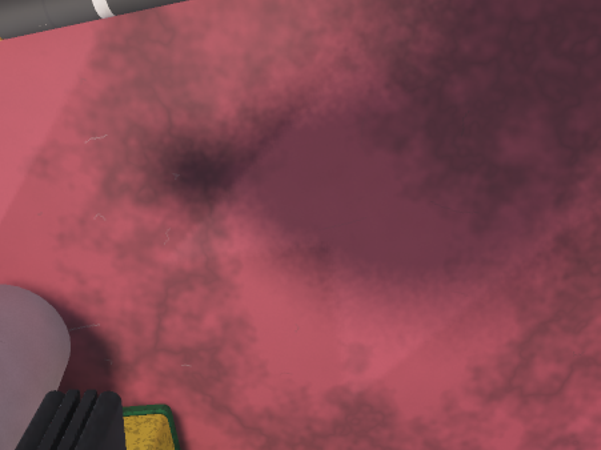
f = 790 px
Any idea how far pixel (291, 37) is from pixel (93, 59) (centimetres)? 6.8 centimeters.
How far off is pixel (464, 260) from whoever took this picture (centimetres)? 29 centimeters.
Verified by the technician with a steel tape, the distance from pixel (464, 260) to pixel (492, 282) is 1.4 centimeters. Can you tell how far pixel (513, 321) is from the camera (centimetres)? 29.3 centimeters.
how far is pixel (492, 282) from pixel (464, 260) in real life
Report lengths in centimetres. 1.4 centimeters.
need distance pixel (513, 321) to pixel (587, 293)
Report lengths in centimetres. 2.8 centimeters.
